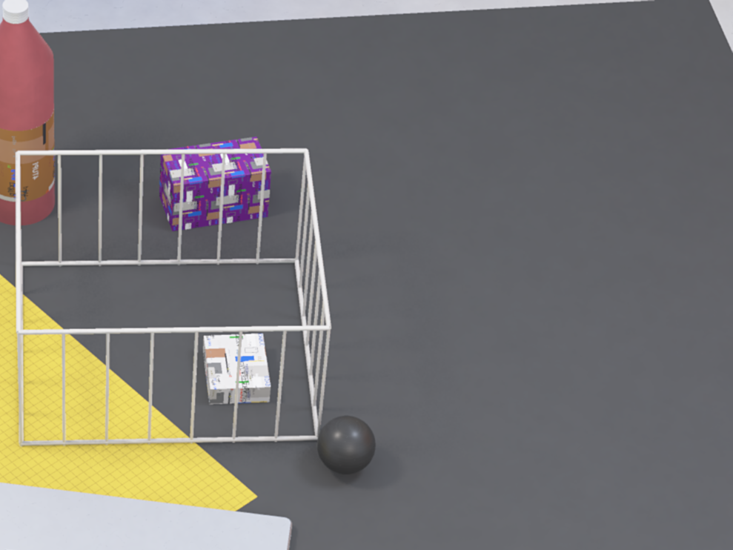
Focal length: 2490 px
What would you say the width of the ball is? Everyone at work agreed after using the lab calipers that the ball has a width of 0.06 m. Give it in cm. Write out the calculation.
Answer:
True size ~ 6.0 cm (given)
So the width is 6.0 cm.
